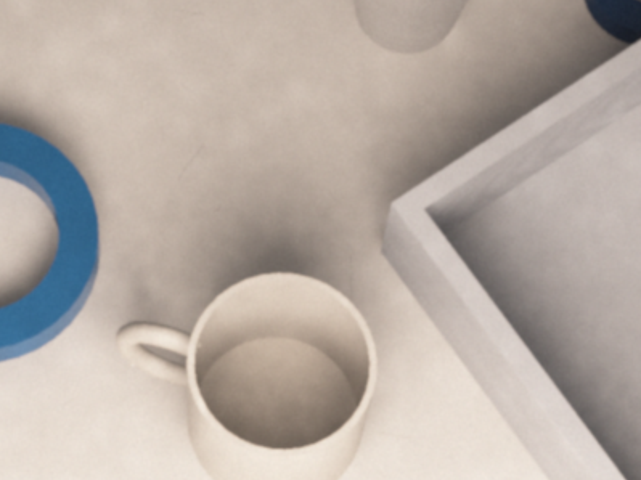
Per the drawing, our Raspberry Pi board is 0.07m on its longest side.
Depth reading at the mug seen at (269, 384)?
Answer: ~1.34m
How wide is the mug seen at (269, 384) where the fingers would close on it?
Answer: ~0.1m
